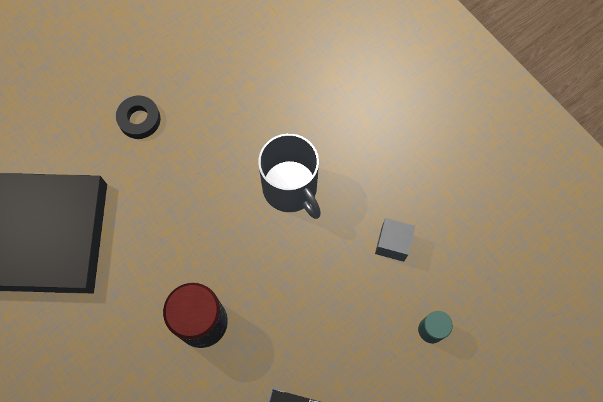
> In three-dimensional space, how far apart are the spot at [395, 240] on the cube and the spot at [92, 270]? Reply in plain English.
The distance from the spot at [395, 240] on the cube to the spot at [92, 270] is 17 inches.
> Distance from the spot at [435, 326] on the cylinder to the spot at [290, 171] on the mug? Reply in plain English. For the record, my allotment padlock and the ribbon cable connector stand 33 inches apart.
As the crow flies, the spot at [290, 171] on the mug to the spot at [435, 326] on the cylinder is 13 inches.
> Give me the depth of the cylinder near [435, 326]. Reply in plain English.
The range from the camera to the cylinder near [435, 326] is 37 inches.
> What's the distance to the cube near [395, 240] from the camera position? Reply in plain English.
Along the camera's viewing axis, the cube near [395, 240] is 39 inches out.
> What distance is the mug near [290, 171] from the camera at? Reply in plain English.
The scene depth at the mug near [290, 171] is 42 inches.
